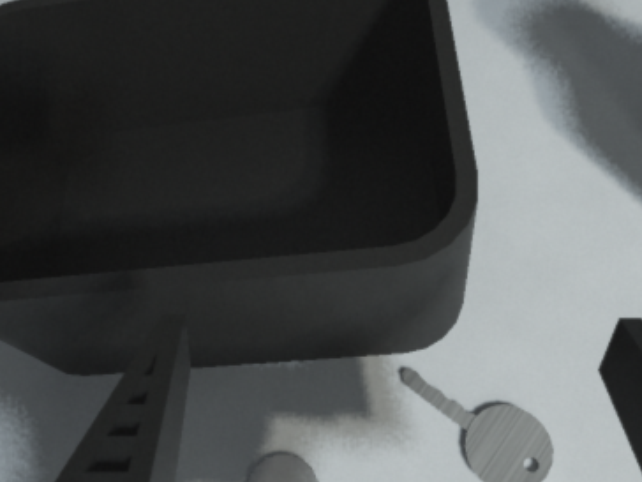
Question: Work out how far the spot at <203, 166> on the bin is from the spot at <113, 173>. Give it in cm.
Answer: I get 3.6cm.

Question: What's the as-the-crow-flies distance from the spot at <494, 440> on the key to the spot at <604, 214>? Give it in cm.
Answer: That's roughly 8.4cm.

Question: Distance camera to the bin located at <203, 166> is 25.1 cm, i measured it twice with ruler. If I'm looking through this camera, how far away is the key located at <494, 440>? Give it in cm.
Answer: The depth is 19.7cm.

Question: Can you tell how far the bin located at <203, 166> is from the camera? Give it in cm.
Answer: The camera is 25.1cm from the bin located at <203, 166>.

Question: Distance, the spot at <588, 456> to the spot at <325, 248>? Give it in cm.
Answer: 10.1cm

